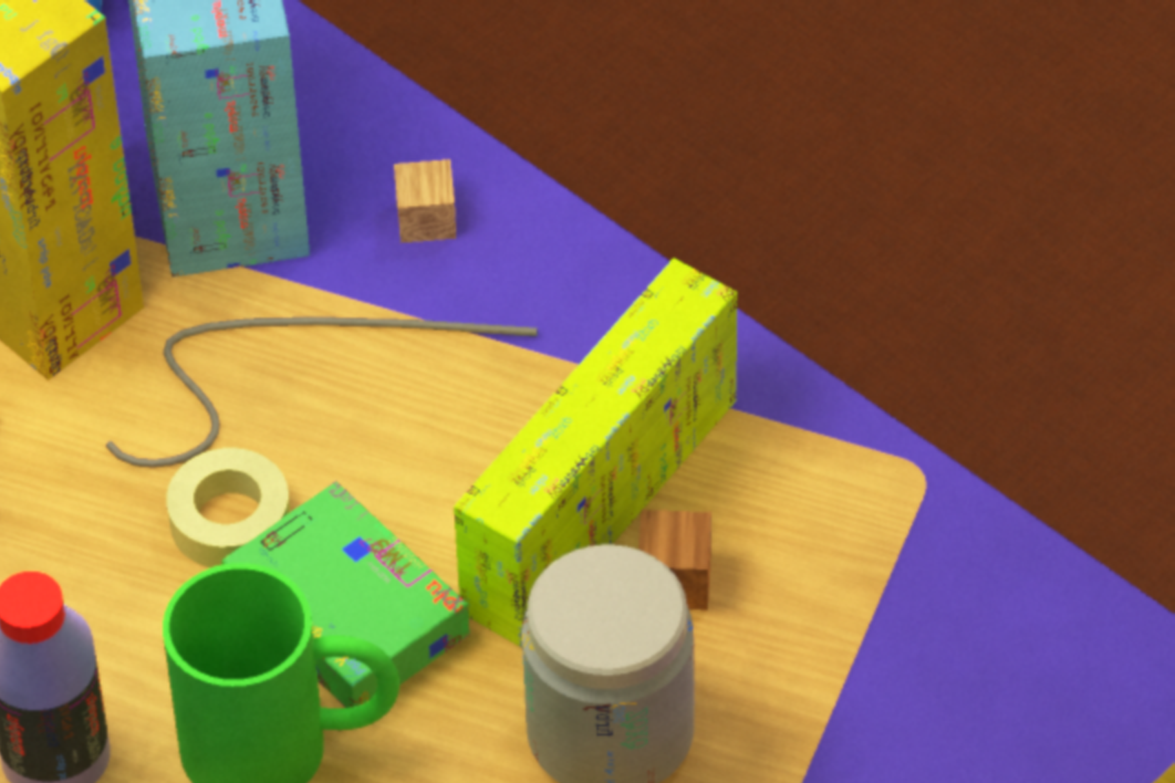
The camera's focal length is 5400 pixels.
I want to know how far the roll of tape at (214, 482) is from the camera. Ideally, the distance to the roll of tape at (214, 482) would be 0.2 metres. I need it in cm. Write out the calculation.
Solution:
Physical size: about 6.0 cm
Opposite edges: (172, 538), (270, 462)
Size in the image = sqrt((270 - 172)^2 + (538 - 462)^2) = 124 px
Depth = focal length * physical size / size in the image = 5400 * 6.0 / 124 = 261.3 cm
